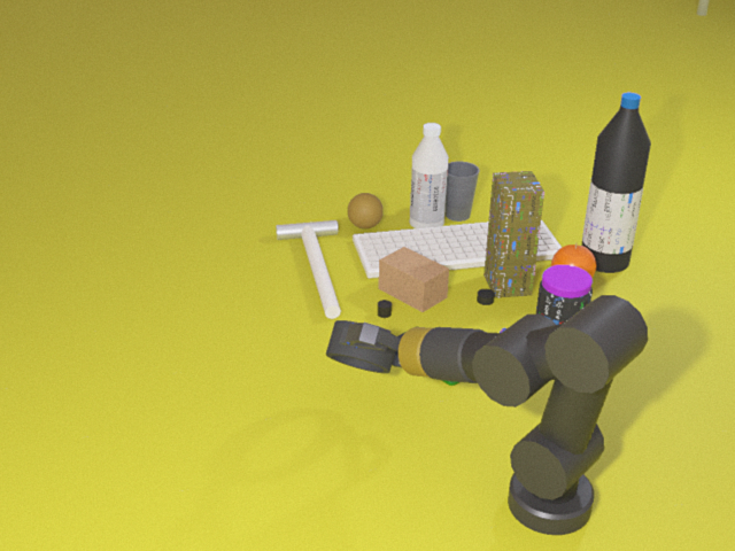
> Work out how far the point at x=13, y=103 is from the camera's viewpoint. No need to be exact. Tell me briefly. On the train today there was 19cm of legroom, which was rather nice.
The depth of the point at x=13, y=103 is 239cm.
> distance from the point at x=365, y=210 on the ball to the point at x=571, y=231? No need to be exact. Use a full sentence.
From the point at x=365, y=210 on the ball to the point at x=571, y=231 it is 39cm.
